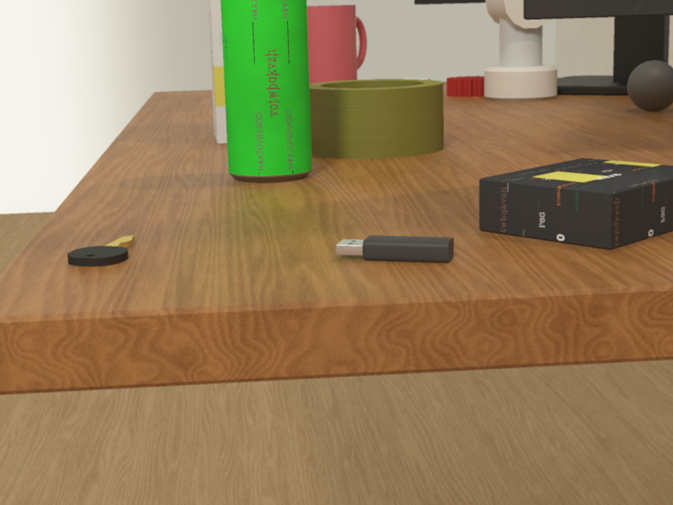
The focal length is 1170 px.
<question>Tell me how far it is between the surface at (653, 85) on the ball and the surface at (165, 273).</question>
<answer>0.691 meters</answer>
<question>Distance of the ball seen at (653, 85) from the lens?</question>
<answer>1.059 meters</answer>
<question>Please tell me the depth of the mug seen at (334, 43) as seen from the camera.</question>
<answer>1.424 meters</answer>
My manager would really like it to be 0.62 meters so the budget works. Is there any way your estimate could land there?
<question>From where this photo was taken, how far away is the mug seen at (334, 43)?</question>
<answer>1.424 meters</answer>
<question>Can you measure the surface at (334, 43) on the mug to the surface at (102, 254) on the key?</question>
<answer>0.953 meters</answer>
